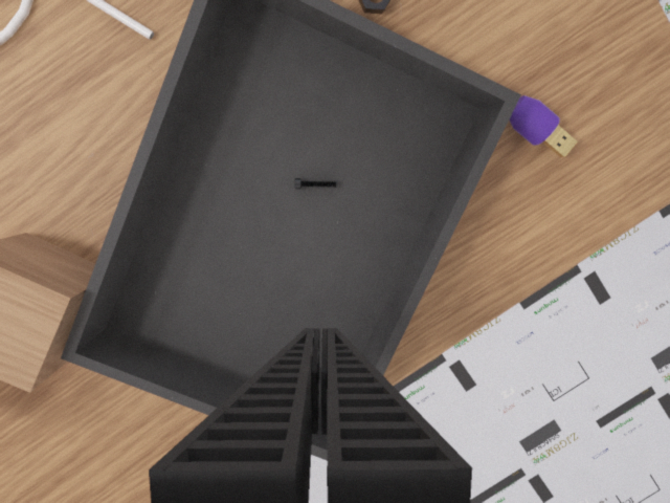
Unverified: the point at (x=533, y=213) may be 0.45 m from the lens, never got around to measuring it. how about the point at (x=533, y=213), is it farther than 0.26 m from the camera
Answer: No.
